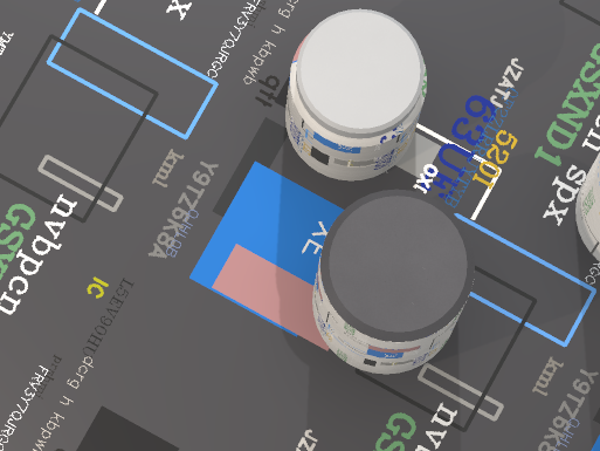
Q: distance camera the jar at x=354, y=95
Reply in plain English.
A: Roughly 1.61 metres from the viewpoint.
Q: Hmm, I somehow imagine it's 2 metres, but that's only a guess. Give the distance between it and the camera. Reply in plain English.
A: Somewhere near 1.61 metres.
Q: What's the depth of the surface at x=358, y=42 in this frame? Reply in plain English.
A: Estimated at 1.62 metres.
